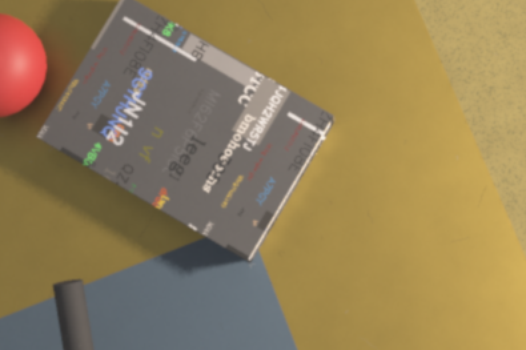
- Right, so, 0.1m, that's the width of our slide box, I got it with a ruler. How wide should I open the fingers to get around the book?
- approximately 0.13m
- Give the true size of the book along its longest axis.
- approximately 0.18m
